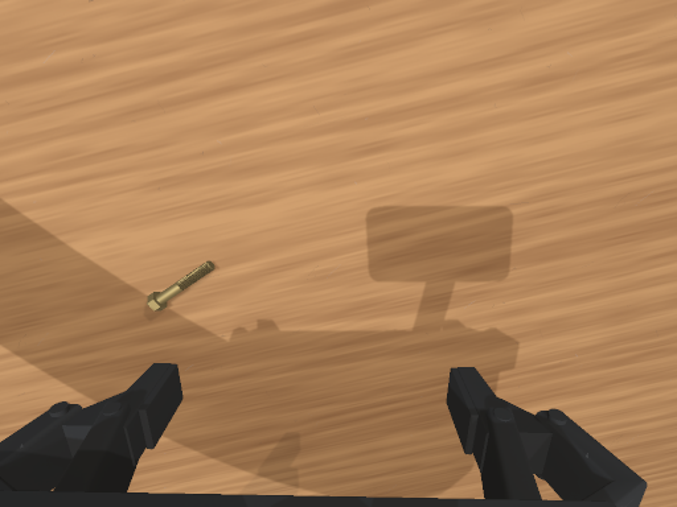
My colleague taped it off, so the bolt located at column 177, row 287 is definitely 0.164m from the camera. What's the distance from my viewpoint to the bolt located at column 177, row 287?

0.164m.

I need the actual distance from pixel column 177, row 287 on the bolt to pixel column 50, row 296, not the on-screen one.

0.062m

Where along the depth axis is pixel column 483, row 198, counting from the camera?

0.163m from the camera.

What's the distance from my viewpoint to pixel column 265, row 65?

0.142m from the camera.

